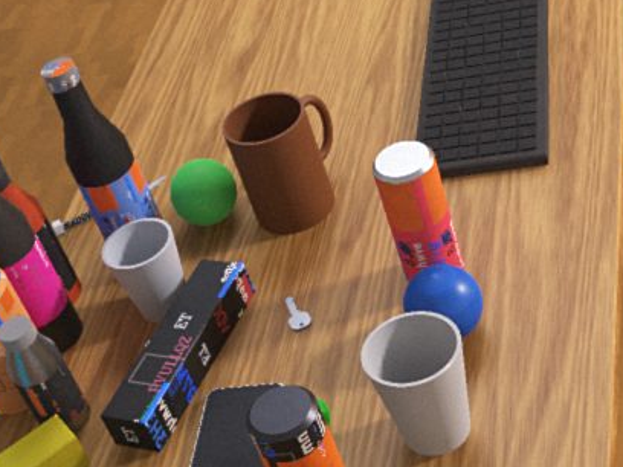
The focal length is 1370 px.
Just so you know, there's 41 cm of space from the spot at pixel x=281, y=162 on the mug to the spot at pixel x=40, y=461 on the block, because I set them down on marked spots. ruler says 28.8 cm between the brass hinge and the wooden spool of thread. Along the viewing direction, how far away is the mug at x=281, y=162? 148.5 cm
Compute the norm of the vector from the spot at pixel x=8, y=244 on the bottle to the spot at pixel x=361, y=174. 42.4 cm
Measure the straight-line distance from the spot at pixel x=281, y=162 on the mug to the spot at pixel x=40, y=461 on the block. 41 cm
